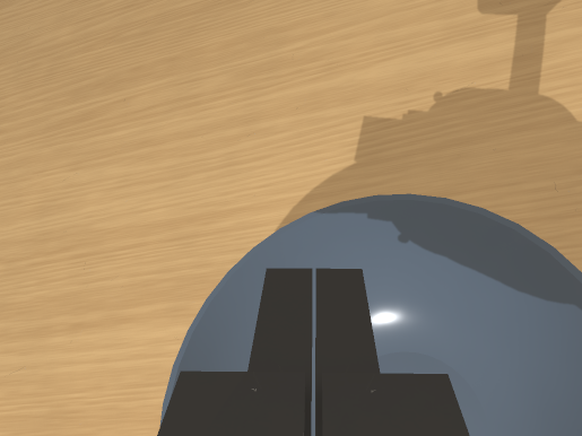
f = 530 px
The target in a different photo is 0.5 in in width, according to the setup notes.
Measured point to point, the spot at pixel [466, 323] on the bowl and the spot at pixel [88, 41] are 18 in apart.
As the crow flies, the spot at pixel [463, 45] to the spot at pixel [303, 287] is 11 in.
